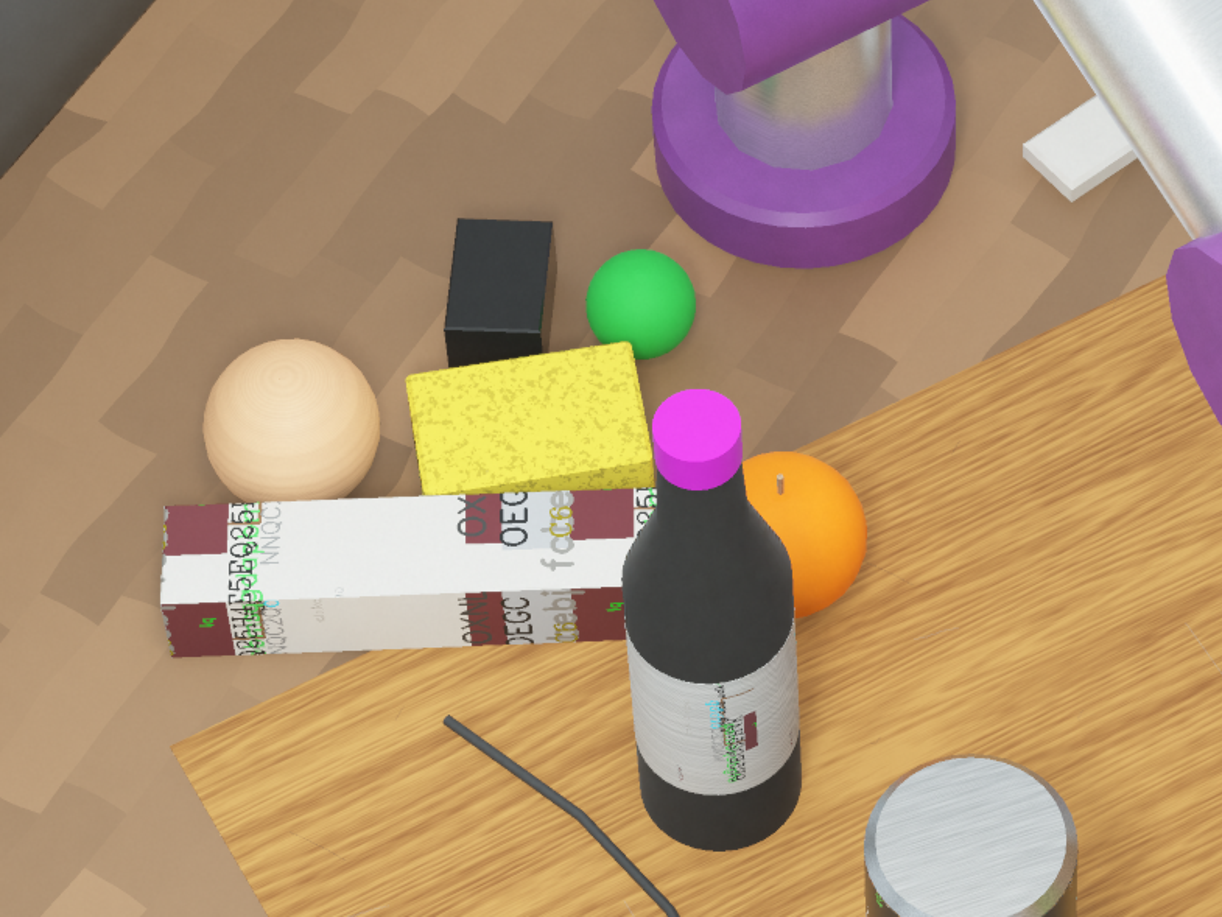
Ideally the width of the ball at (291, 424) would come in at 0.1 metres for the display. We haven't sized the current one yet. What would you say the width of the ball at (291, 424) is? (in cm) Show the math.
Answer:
Distance ≈ 218.1 cm
Opposite edges: (204, 423), (378, 417)
Span in pixels = √((378 - 204)² + (423 - 417)²) = 174 px
Focal length ≈ 5790 px
Physical span = distance · span in pixels / focal length = 218.1 · 174 / 5790 = 6.6 cm
